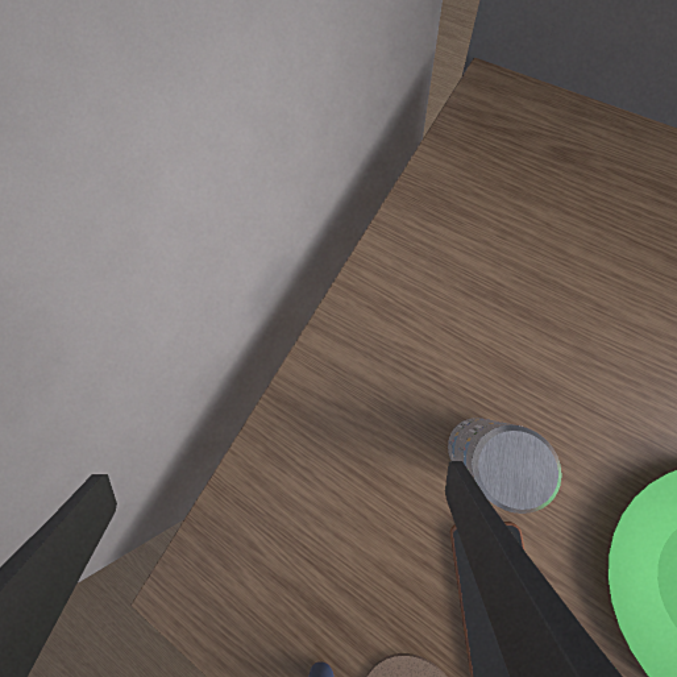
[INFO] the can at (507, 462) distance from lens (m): 0.29
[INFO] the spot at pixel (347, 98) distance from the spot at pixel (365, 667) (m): 0.6
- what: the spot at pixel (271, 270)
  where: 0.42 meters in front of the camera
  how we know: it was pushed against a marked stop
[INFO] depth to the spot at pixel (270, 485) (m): 0.41
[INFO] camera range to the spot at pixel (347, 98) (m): 0.36
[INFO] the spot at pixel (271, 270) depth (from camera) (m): 0.42
